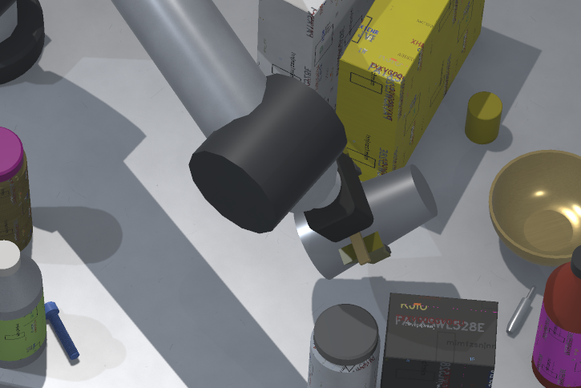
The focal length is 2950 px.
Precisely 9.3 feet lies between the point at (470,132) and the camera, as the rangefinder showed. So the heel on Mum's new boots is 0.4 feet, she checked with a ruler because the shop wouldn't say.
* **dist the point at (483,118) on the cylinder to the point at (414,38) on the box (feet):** 0.5
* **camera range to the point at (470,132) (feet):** 9.3
